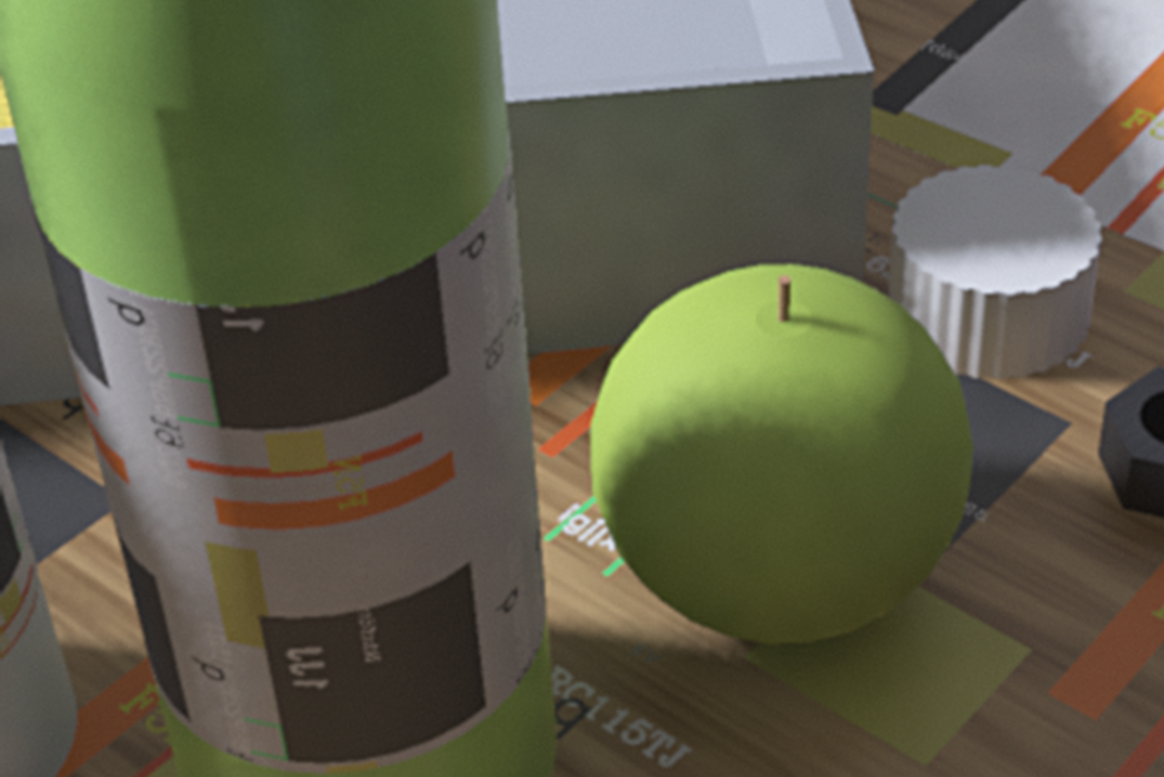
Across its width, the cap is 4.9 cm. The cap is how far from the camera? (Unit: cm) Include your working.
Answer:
True span = 4.9 cm (from the question)
Edge pixels: (892, 264), (1094, 279)
Span in the image = √((1094 - 892)² + (279 - 264)²) = 203 px
Focal length ≈ 2280 px
Depth = focal length × true span / span in the image = 2280 × 4.9 / 203 = 55.0 cm
